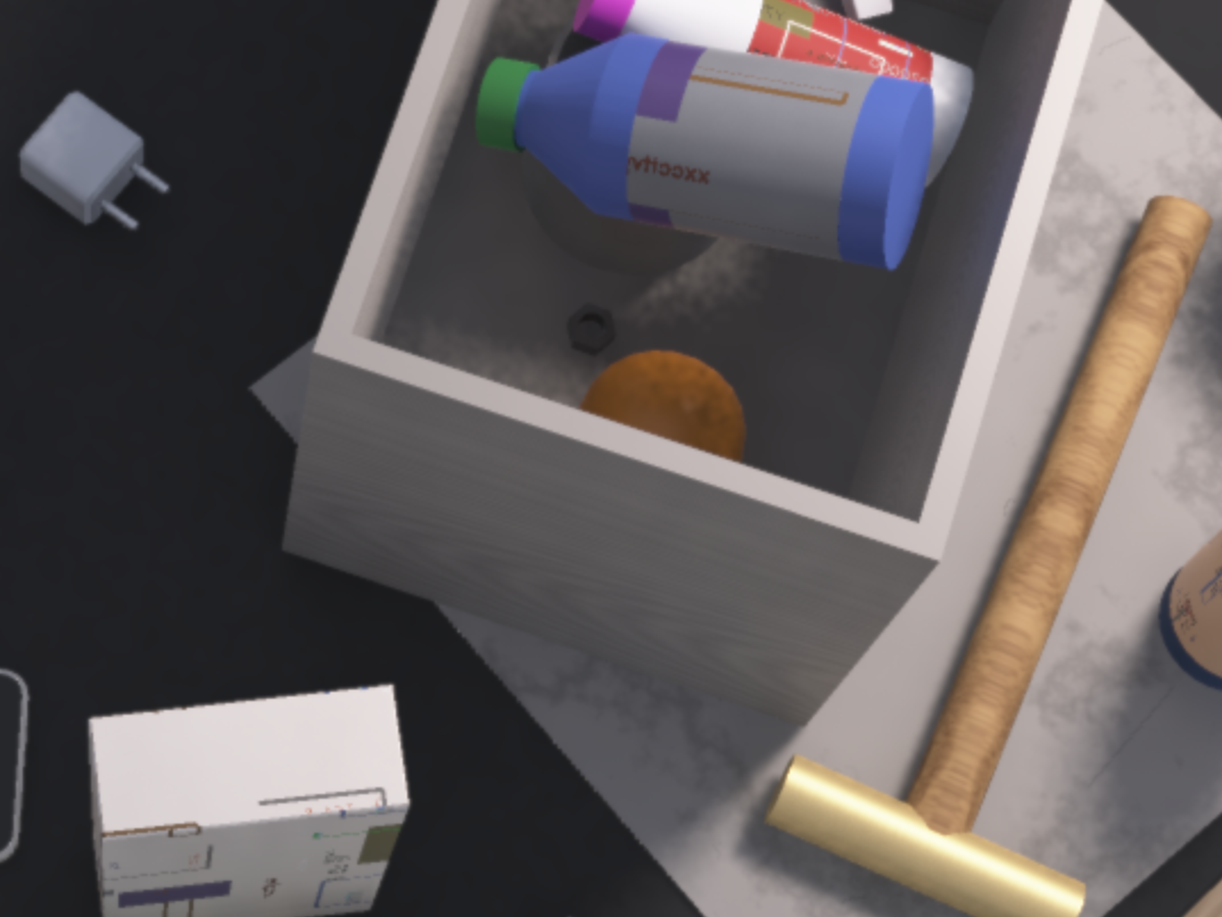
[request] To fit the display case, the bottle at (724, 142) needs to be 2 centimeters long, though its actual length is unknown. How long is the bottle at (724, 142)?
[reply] Around 15 centimeters.
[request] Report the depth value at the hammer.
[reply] Around 124 centimeters.
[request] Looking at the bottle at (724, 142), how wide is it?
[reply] Around 6 centimeters.
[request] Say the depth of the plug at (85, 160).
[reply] Around 129 centimeters.
